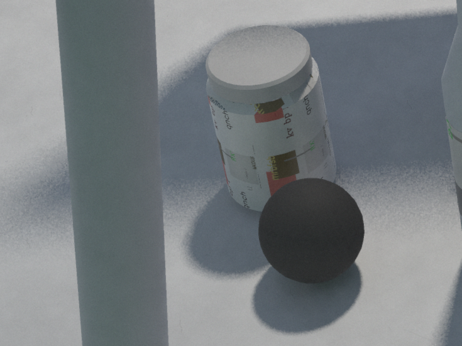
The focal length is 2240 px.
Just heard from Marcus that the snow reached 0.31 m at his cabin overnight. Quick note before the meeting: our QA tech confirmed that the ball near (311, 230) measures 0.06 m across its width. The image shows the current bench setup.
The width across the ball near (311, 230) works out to 0.06 m.
